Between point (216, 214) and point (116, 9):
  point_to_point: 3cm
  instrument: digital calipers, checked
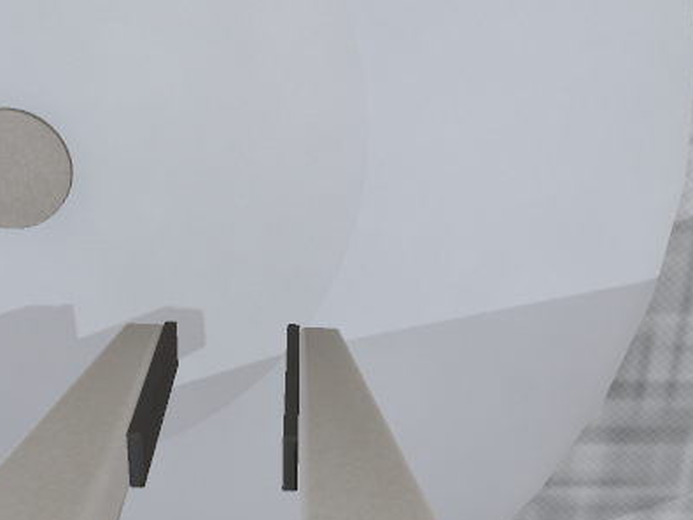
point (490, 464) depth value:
11cm
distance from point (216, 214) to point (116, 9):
3cm
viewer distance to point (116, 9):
10cm
